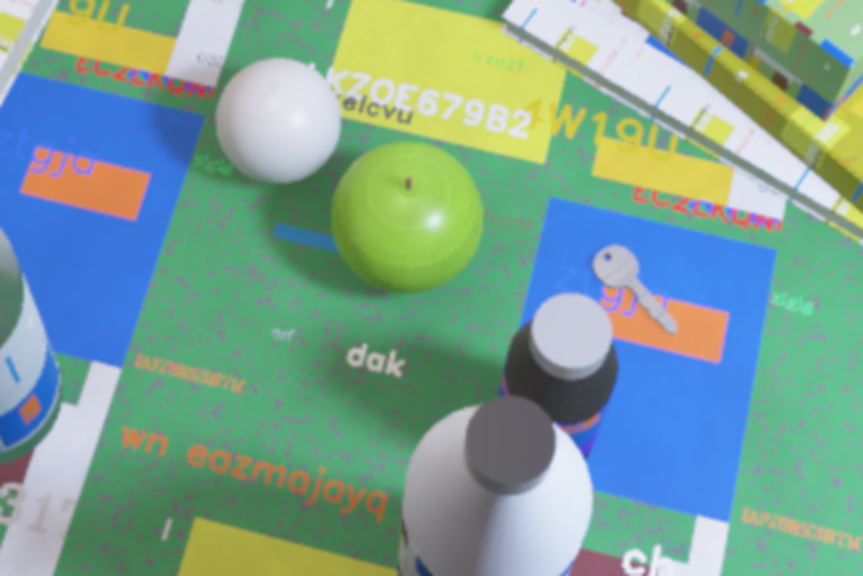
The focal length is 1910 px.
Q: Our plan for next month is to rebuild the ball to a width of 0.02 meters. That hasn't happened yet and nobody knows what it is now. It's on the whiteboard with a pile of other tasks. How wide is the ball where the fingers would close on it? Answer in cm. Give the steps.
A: Distance from the camera ~ 85.2 cm
Opposite edges: (218, 120), (340, 120)
Span in pixels = 340 - 218 = 122 px
True span = distance from the camera * span in pixels / focal length = 85.2 * 122 / 1910 = 5.4 cm
